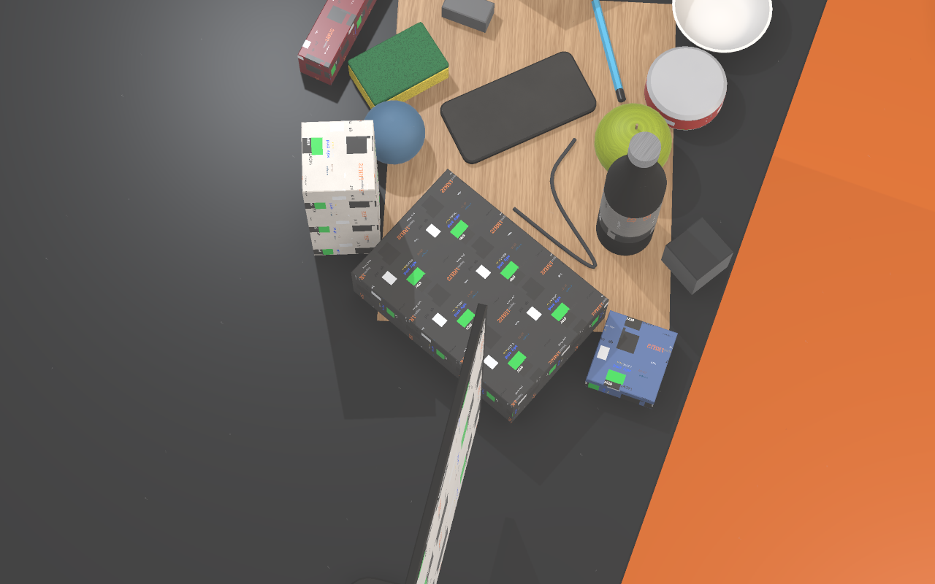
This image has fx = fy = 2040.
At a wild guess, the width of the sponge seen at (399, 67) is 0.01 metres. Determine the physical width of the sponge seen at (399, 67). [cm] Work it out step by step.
Distance ≈ 215.9 cm
Endpoints: (384, 41), (413, 95)
Size in pixels = √((413 - 384)² + (95 - 41)²) = 61 px
True size = distance × size in pixels / focal length = 215.9 × 61 / 2040 = 6.5 cm
